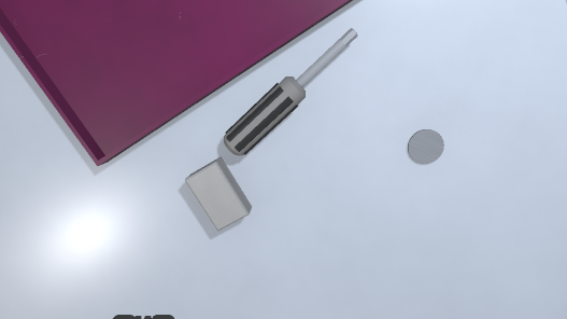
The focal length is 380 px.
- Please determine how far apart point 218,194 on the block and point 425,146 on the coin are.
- 0.146 metres
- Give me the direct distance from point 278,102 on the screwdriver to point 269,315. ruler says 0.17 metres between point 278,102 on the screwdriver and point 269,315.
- 0.17 metres
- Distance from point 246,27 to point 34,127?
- 0.174 metres
